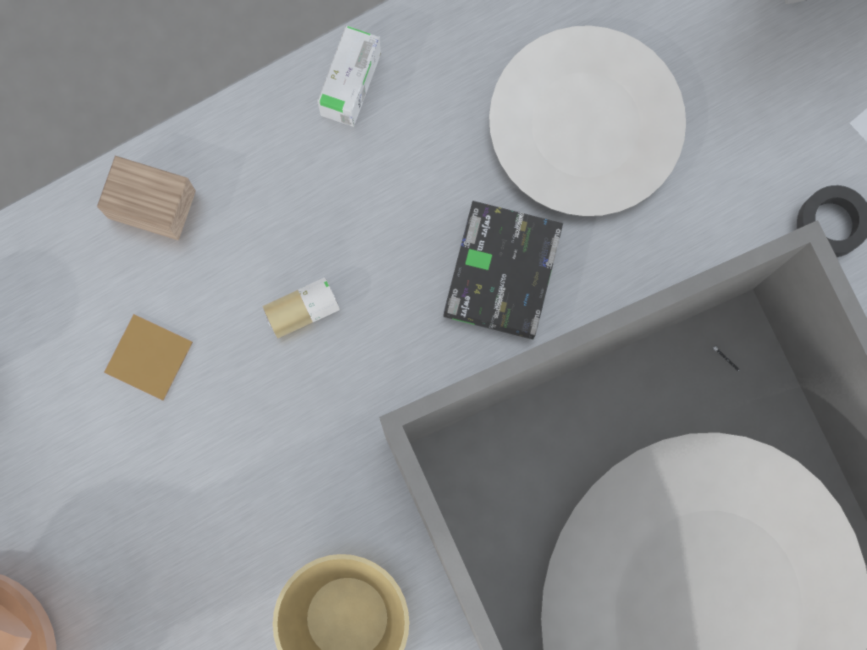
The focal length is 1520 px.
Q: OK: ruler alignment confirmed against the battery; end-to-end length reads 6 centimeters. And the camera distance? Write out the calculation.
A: Actual size ≈ 6.0 cm (from the question)
Edges: (268, 323), (332, 293)
Size in pixels = √((332 − 268)² + (323 − 293)²) = 71 px
Distance = focal length × actual size / size in pixels = 1520 × 6.0 / 71 = 128.5 cm
